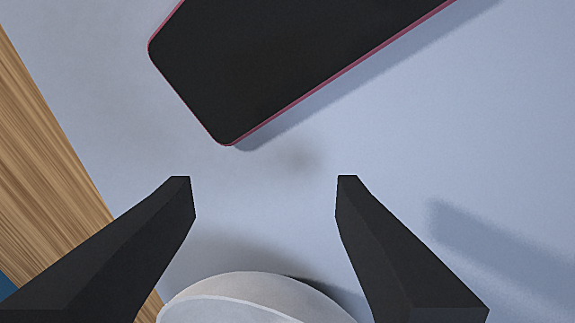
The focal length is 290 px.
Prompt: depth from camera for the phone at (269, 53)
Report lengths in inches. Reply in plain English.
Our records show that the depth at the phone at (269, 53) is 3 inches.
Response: The camera sees the phone at (269, 53) at a depth of 3 inches.

